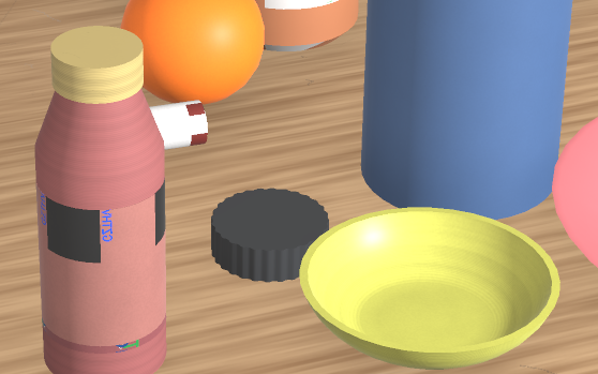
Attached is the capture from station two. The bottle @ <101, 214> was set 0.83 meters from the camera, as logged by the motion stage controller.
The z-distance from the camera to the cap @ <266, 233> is 0.941 meters.
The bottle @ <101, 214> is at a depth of 0.83 meters.
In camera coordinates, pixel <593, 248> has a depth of 0.923 meters.
